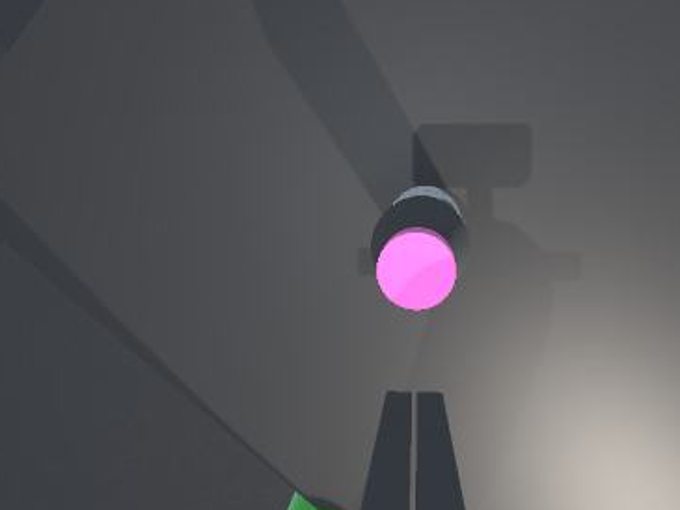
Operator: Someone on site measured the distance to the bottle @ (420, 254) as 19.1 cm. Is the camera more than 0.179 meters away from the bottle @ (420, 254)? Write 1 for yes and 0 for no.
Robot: 1
